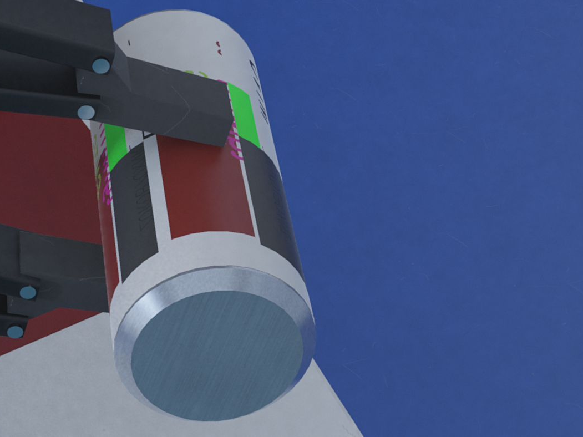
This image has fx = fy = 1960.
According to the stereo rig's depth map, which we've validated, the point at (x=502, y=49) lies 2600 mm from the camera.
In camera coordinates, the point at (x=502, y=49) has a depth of 2600 mm.
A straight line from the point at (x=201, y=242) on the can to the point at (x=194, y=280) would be 19 mm long.
